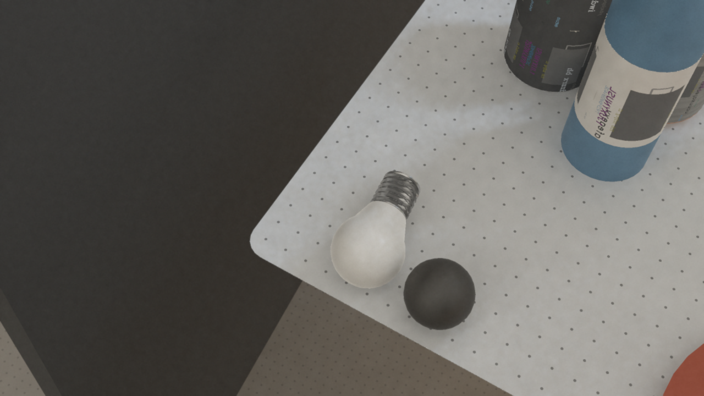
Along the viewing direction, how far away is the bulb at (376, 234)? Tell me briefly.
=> Measured from the camera, the bulb at (376, 234) is 58.1 cm away.
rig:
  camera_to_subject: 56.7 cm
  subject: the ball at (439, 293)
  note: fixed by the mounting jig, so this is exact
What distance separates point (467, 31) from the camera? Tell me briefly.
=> The distance from the camera to point (467, 31) is 72.8 cm.
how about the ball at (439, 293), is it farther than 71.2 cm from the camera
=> no
